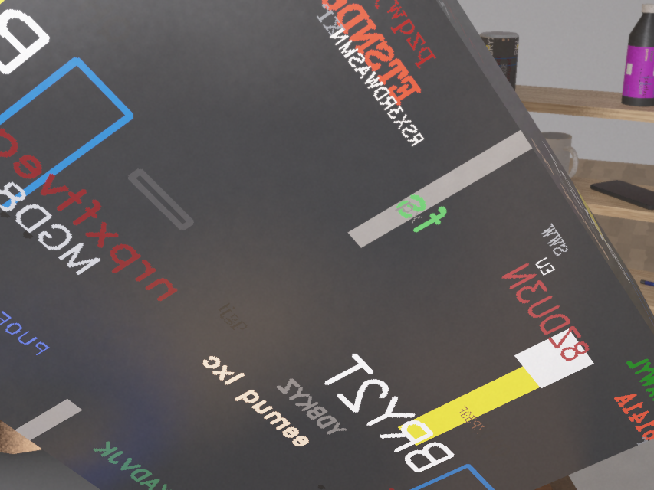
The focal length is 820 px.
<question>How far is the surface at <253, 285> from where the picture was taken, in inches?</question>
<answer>about 7.4 inches</answer>
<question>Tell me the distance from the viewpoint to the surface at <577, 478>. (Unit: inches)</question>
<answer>about 17.8 inches</answer>
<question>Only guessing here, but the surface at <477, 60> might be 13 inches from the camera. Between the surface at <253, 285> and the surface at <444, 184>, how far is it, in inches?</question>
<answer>about 2 inches</answer>
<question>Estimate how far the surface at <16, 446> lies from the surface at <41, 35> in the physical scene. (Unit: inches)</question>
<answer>about 12.3 inches</answer>
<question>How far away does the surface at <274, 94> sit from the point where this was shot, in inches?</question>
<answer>about 6.3 inches</answer>
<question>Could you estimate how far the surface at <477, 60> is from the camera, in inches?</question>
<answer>about 6.4 inches</answer>
